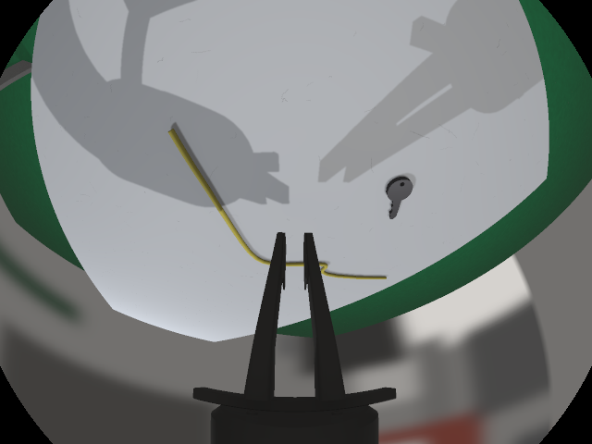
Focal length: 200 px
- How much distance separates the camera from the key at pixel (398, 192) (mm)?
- 140 mm
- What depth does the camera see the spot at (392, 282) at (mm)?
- 276 mm
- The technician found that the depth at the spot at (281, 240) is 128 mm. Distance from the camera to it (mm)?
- 128 mm
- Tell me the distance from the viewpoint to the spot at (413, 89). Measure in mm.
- 90 mm
